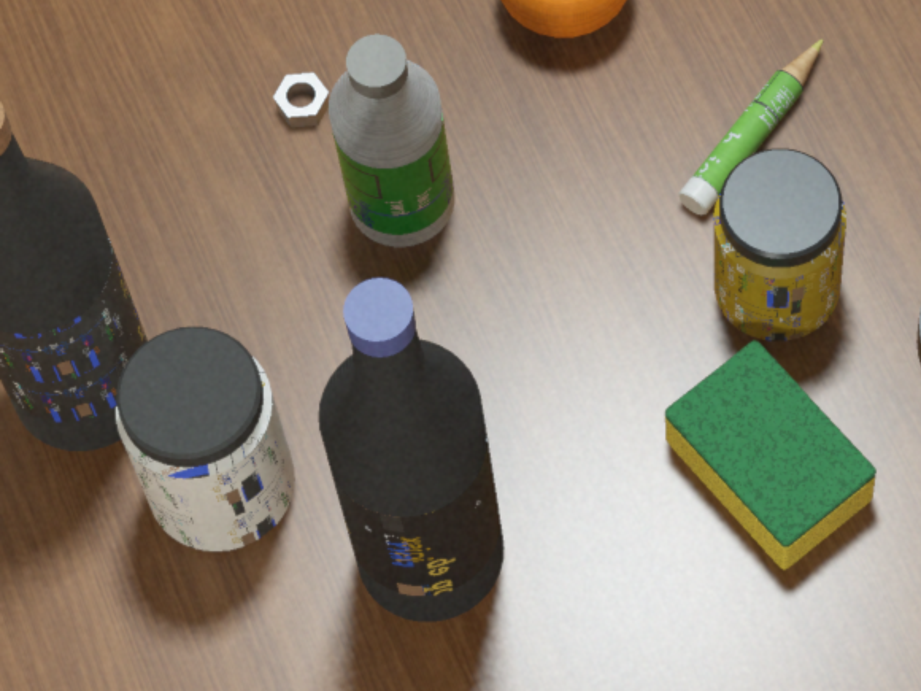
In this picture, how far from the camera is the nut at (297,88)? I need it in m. About 1.78 m.
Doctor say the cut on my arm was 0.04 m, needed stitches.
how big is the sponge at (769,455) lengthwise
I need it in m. Around 0.1 m long.
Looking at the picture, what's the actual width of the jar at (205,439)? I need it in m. I'd put it at 0.07 m.
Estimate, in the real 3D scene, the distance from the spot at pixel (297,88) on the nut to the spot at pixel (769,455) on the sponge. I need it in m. They're about 0.35 m apart.
